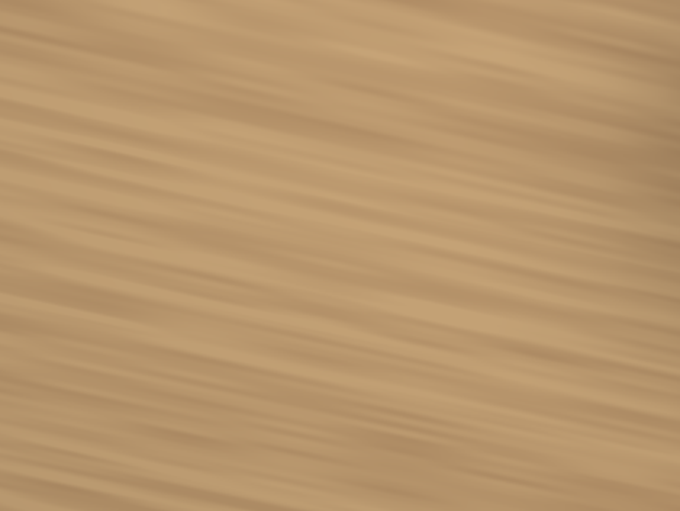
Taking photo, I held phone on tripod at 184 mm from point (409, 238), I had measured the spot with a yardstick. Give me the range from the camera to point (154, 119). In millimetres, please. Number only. 182
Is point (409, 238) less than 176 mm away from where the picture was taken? nope
